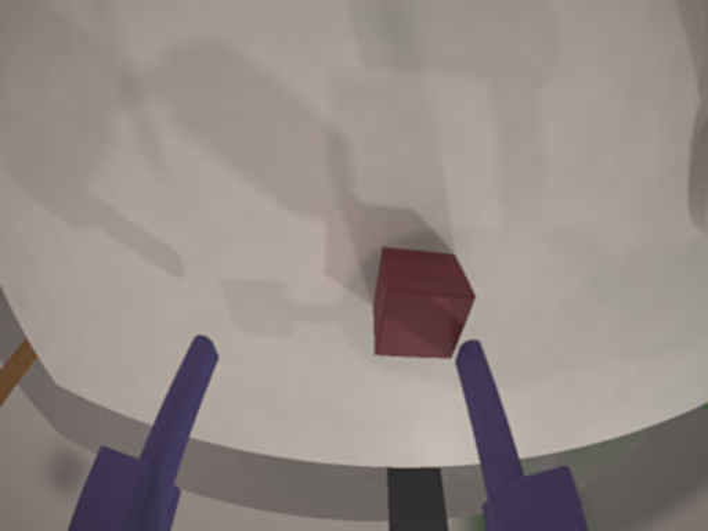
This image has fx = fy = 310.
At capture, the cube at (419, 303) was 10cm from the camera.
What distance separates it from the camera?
10cm
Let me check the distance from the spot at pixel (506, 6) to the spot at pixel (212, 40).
10.5cm
